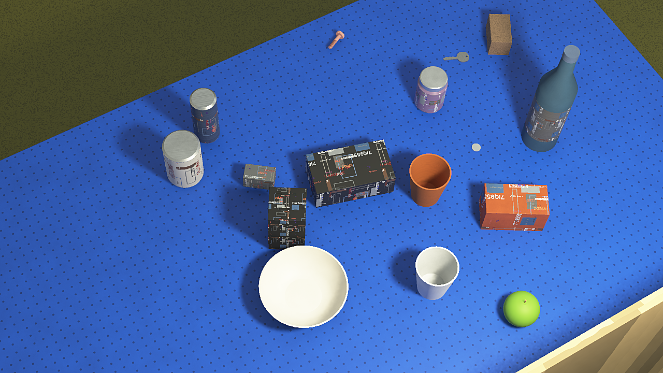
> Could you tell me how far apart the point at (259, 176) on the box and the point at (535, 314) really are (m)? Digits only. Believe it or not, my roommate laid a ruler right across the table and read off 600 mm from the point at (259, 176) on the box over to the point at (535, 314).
0.6
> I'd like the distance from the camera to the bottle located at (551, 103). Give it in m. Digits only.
2.11
